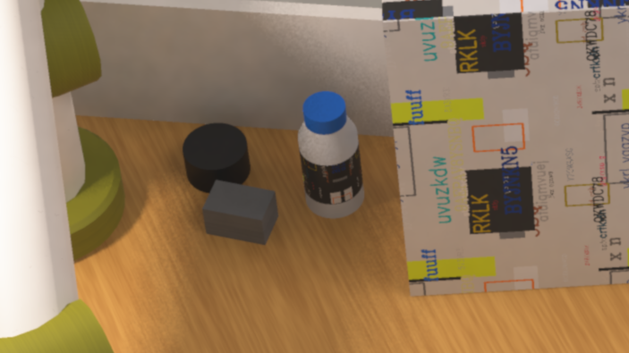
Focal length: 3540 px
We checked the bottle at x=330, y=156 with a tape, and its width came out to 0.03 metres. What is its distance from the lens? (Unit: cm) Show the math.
True size ≈ 3.0 cm (as stated)
Edges: (301, 158), (358, 151)
Size in the image = √((358 - 301)² + (158 - 151)²) = 57 px
Depth = focal length · true size / size in the image = 3540 · 3.0 / 57 = 186.3 cm
